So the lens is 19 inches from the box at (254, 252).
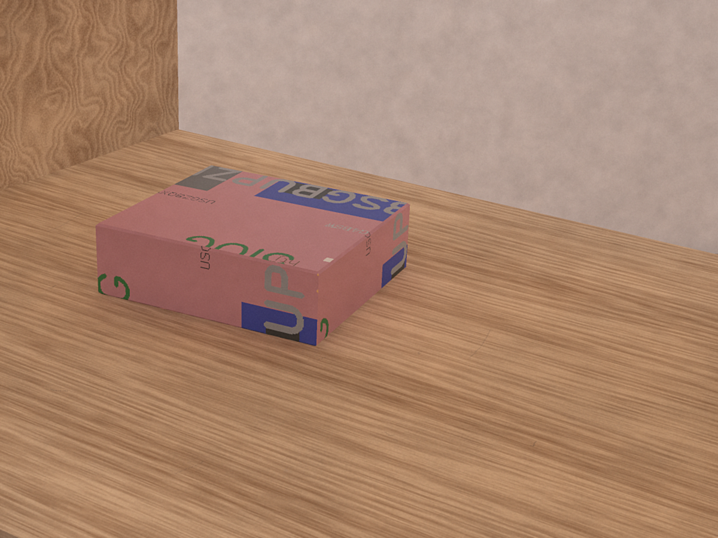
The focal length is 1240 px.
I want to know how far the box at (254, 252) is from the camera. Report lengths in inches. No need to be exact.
19 inches
